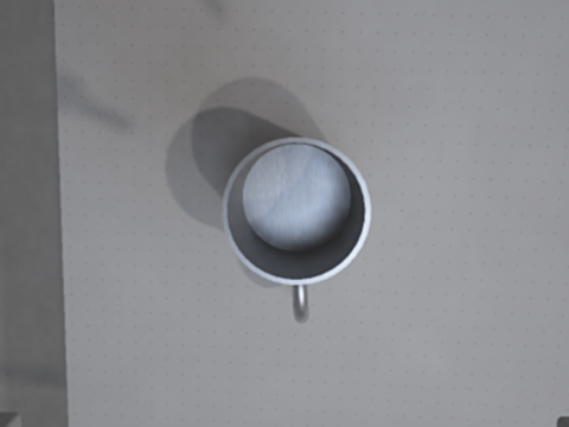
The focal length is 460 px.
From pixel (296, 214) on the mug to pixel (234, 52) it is 129 millimeters.
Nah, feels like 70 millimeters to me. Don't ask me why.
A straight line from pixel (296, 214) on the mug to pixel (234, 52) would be 129 millimeters long.
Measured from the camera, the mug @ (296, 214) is 353 millimeters away.
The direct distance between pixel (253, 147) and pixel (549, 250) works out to 240 millimeters.
